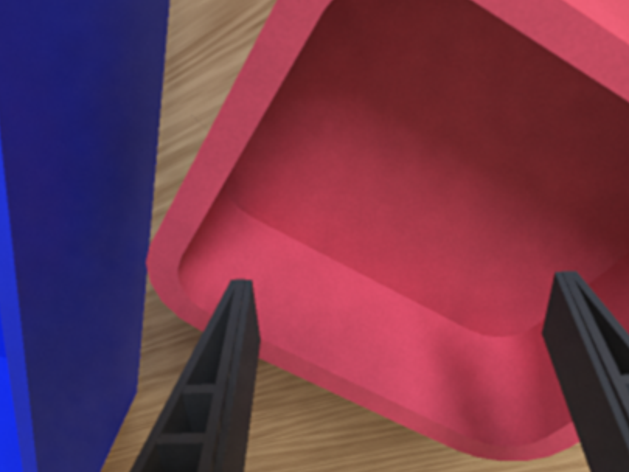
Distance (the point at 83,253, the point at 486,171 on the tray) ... 8.9 centimeters
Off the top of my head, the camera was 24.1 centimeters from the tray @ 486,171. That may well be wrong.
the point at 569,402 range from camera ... 11.5 centimeters
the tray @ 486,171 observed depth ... 14.6 centimeters
